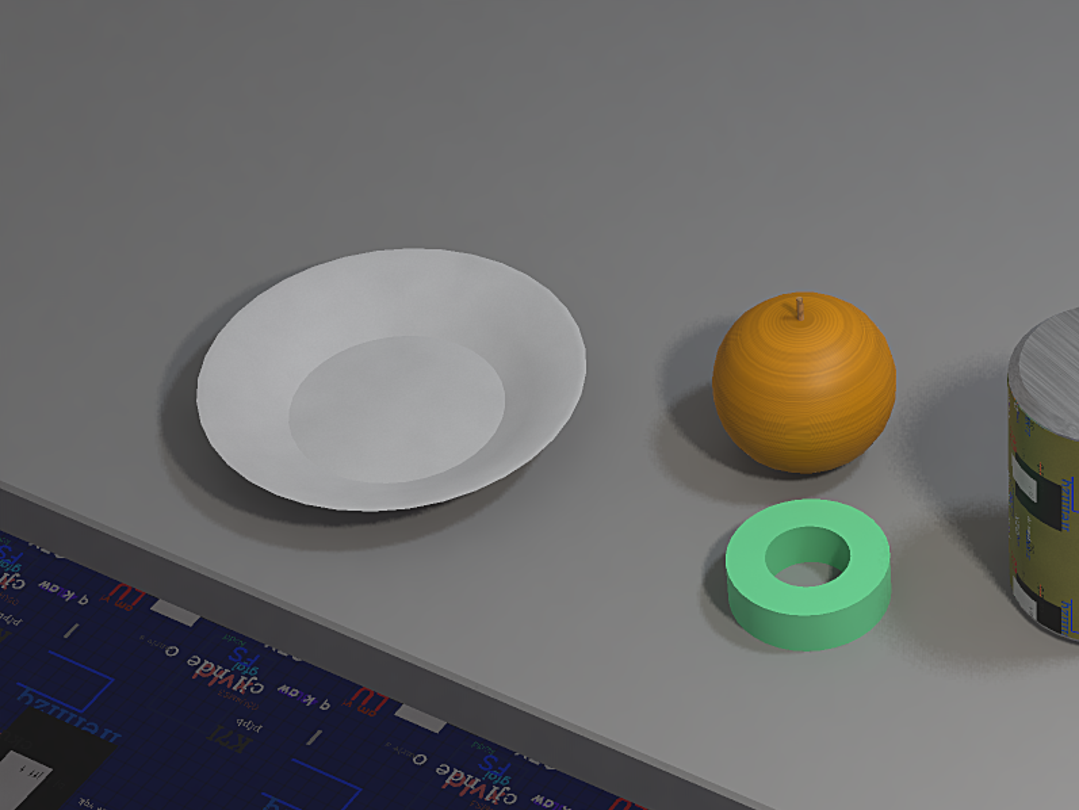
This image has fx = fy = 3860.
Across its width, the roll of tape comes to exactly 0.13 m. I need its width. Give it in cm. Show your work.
Real span = 13.0 cm (as stated)
So the width is 13.0 cm.
